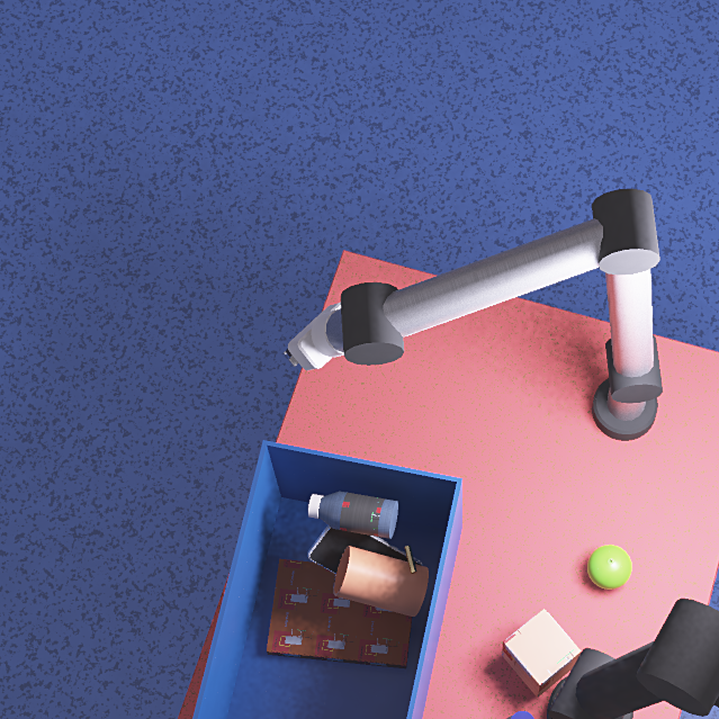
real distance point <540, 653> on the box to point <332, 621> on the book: 0.29m
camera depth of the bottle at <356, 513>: 2.44m
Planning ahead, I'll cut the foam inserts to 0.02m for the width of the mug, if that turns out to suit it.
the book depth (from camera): 2.56m
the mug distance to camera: 2.46m
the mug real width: 0.06m
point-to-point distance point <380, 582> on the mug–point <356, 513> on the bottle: 0.1m
